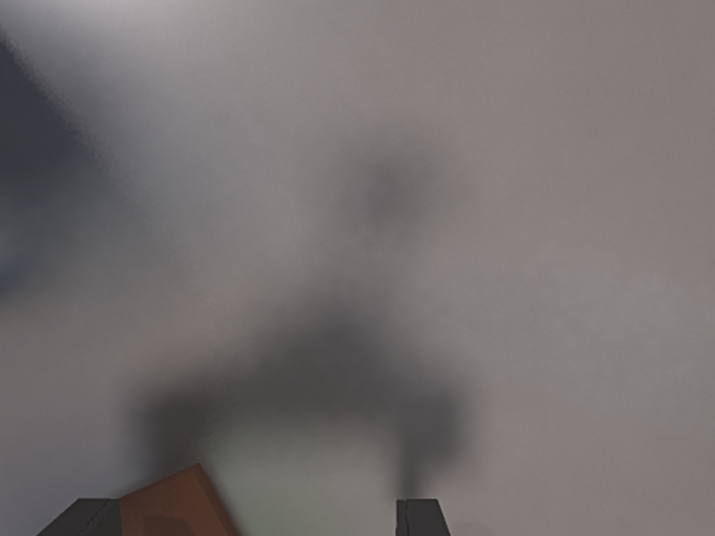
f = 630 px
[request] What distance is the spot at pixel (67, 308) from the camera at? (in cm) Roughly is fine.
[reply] Around 16 cm.
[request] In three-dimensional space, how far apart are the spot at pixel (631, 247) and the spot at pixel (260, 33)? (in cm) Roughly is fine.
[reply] Looks like 10 cm.
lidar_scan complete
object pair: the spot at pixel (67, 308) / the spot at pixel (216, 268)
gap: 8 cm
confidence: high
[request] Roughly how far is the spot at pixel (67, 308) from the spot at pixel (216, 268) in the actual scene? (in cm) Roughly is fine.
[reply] 8 cm
